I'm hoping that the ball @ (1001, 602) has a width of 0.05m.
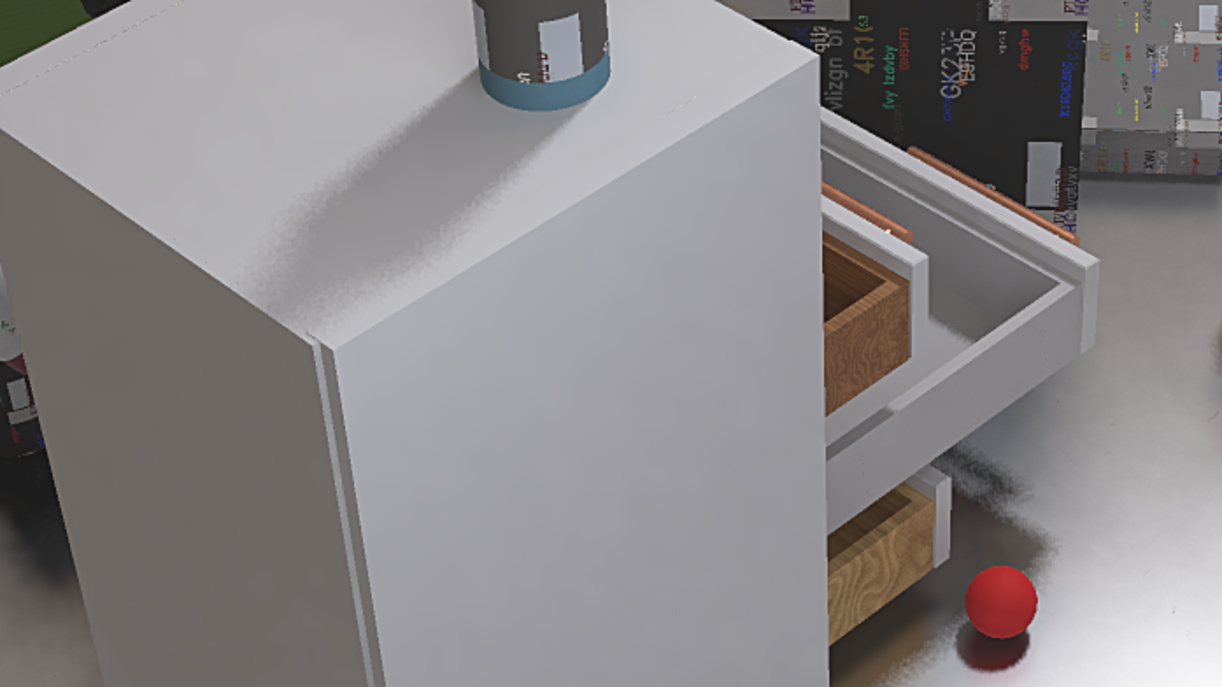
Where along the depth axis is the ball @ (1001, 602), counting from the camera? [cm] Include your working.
Physical size: about 3.8 cm
Edge pixels: (966, 602), (1037, 602)
Size in pixels = 1037 - 966 = 71 px
Focal length: about 3090 px
Distance from the camera = focal length * physical size / size in pixels = 3090 * 3.8 / 71 = 165.4 cm
